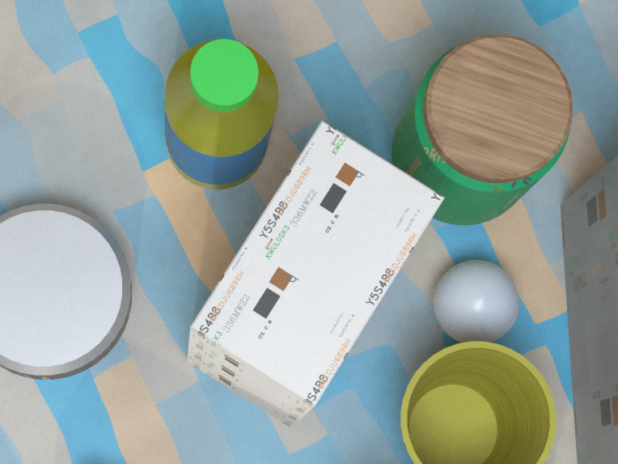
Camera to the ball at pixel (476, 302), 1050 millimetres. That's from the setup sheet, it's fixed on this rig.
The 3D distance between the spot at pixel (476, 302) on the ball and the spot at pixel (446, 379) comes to 48 millimetres.
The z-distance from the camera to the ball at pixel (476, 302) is 1050 millimetres.
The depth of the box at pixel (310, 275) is 904 millimetres.
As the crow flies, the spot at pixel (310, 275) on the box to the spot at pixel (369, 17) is 260 millimetres.
